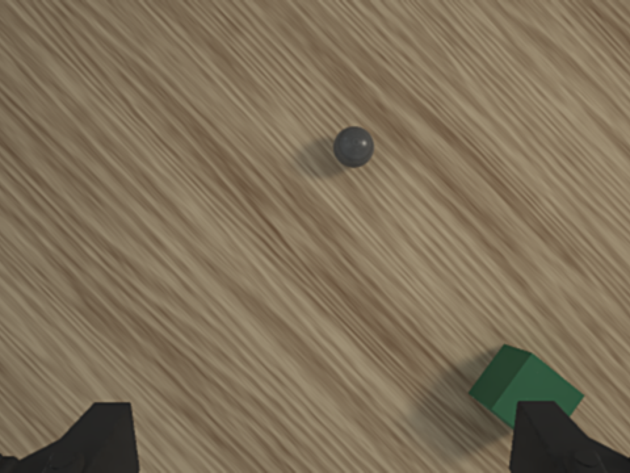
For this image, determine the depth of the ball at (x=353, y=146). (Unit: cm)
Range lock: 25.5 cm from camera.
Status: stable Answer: 25.5 cm.
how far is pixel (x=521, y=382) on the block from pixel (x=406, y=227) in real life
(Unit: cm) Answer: 9.7 cm.
